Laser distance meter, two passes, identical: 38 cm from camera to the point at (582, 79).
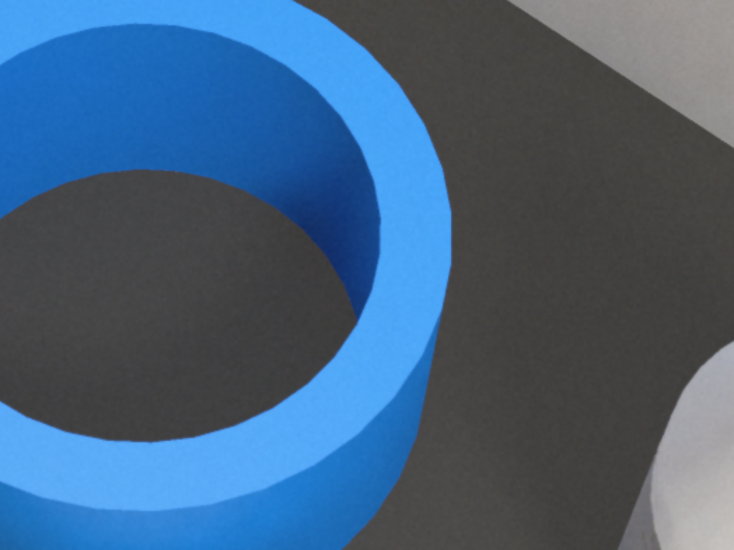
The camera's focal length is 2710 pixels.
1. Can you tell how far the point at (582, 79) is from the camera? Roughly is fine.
38 cm
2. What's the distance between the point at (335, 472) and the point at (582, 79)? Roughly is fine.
approximately 9 cm
